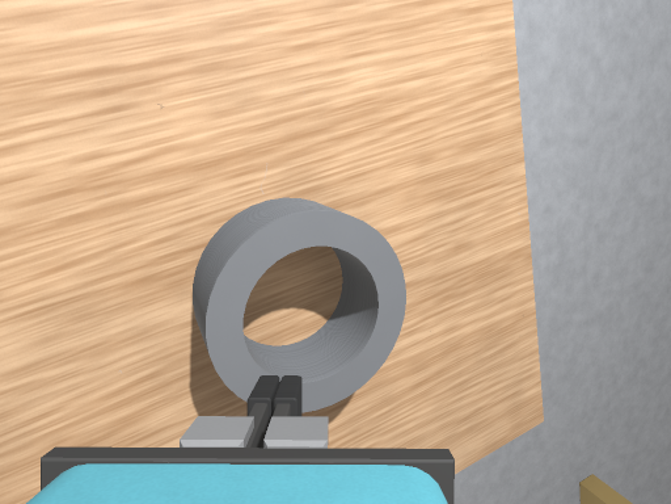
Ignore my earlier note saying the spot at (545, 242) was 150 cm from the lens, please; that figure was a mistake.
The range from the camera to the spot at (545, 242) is 169.4 cm.
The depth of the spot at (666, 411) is 233.1 cm.
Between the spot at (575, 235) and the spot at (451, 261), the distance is 164.3 cm.
